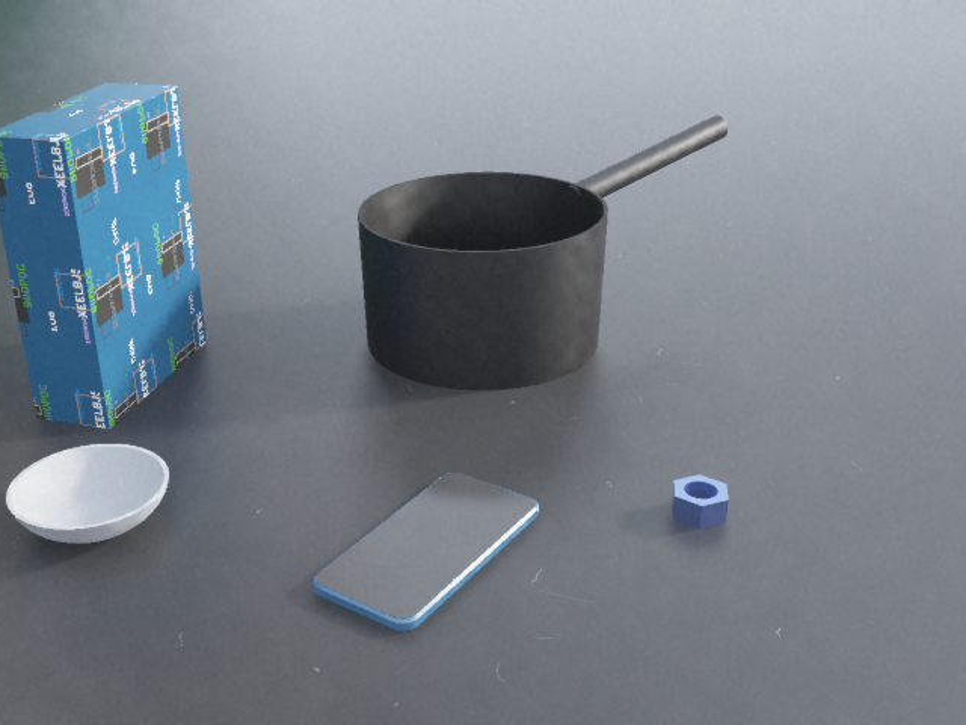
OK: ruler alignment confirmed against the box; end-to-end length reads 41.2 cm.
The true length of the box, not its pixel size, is 41.2 cm.
